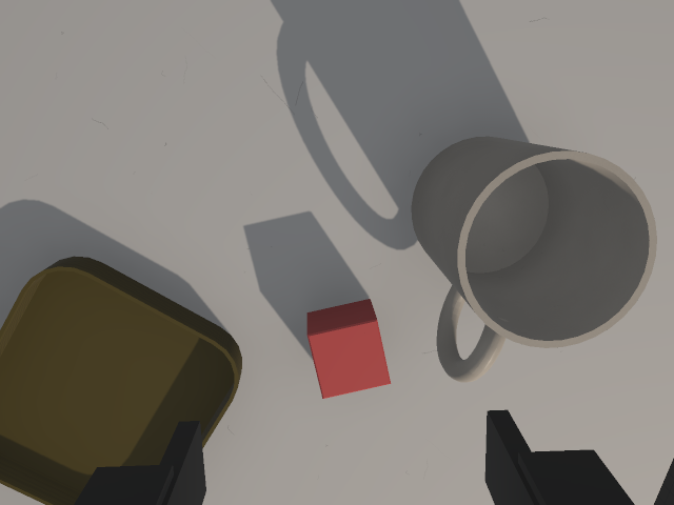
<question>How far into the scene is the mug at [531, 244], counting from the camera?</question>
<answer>34.9cm.</answer>
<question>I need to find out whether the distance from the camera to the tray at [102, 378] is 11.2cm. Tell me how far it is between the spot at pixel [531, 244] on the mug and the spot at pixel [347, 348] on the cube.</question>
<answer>11.7cm.</answer>
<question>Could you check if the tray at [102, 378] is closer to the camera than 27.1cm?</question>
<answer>No.</answer>
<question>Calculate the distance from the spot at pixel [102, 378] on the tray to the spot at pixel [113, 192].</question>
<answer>10.5cm.</answer>
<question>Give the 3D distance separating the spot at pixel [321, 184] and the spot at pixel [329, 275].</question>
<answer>5cm.</answer>
